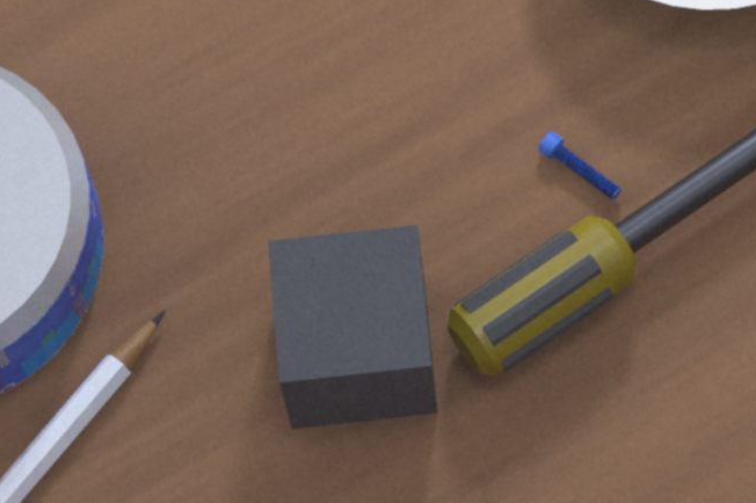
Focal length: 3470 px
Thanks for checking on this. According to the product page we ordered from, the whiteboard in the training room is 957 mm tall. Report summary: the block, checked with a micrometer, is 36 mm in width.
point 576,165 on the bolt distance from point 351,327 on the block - 82 mm
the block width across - 36 mm
